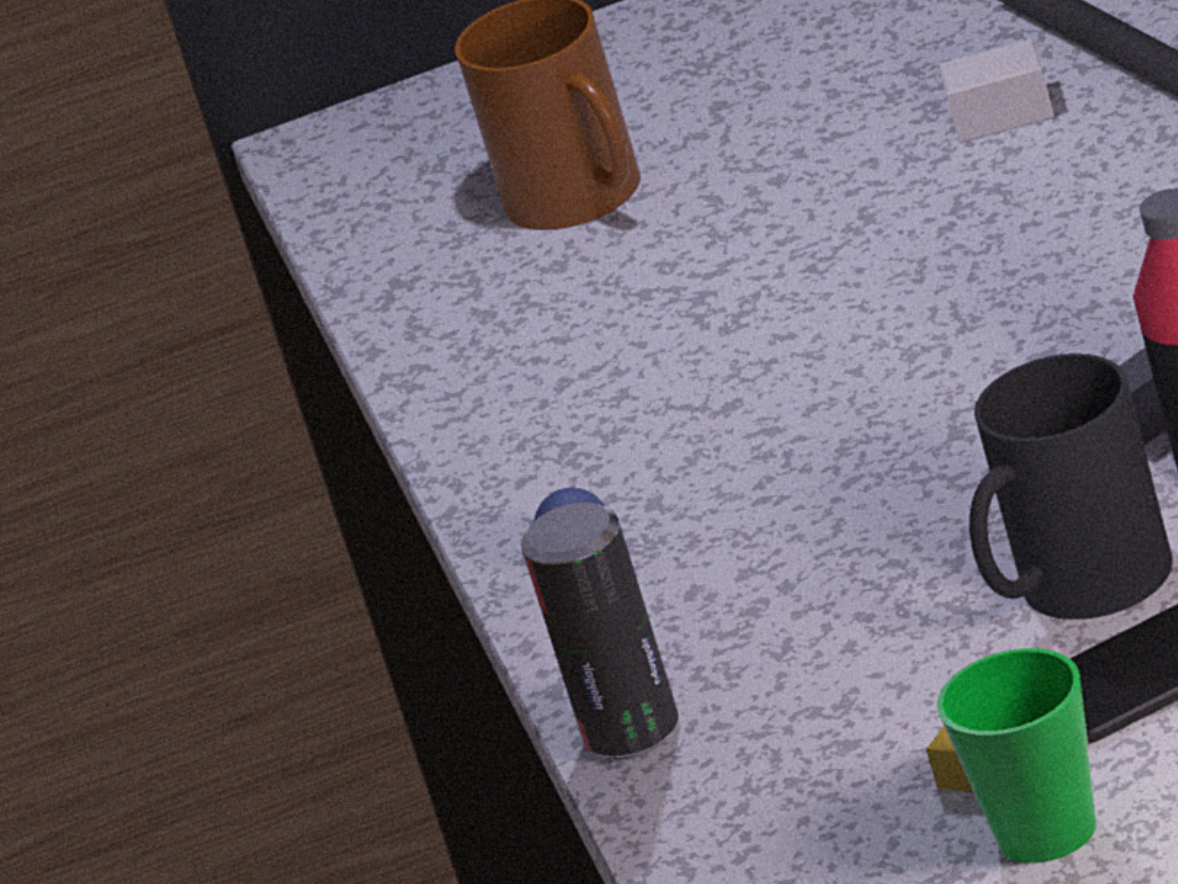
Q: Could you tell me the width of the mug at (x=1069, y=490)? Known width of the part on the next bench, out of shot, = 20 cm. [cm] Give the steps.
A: Distance ≈ 382.9 cm
Edges: (970, 513), (1147, 467)
Span in pixels = √((1147 − 970)² + (513 − 467)²) = 183 px
Focal length ≈ 7310 px
Real span = distance × span in pixels ÷ focal length = 382.9 × 183 ÷ 7310 = 9.6 cm
